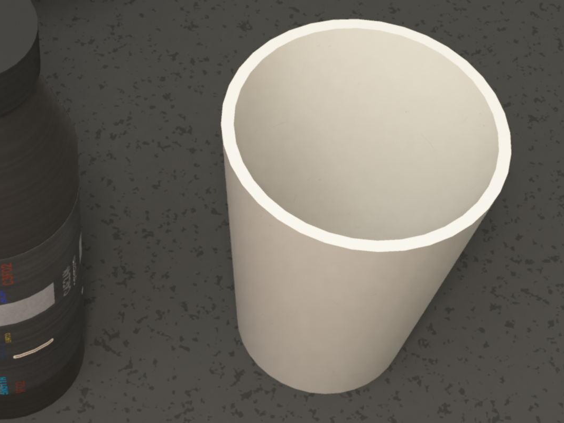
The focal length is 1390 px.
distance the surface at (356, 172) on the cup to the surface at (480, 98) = 0.06 metres
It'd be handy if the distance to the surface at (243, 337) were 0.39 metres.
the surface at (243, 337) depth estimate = 0.4 metres
